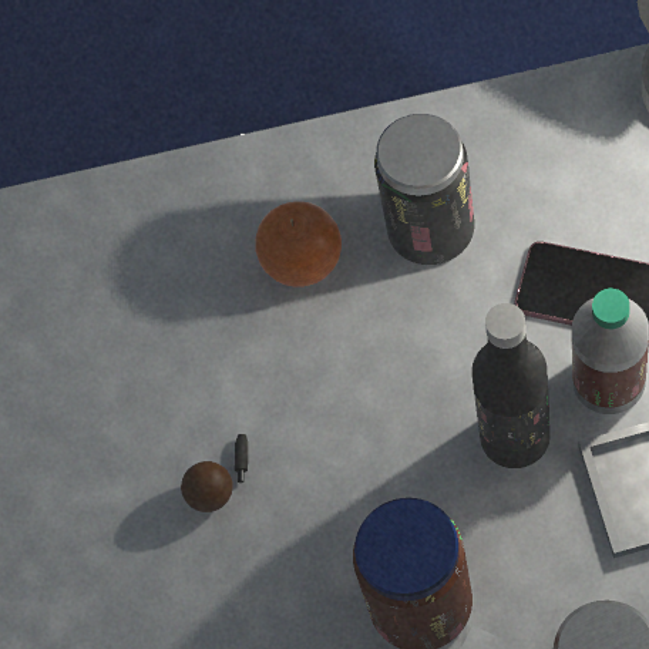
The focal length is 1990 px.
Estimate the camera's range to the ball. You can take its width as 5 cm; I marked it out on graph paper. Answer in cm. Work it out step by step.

Physical size = 5.0 cm (from the question)
Edges: (181, 486), (232, 486)
Size in pixels = 232 - 181 = 51 px
Distance from the camera = focal length × physical size / size in pixels = 1990 × 5.0 / 51 = 195.1 cm
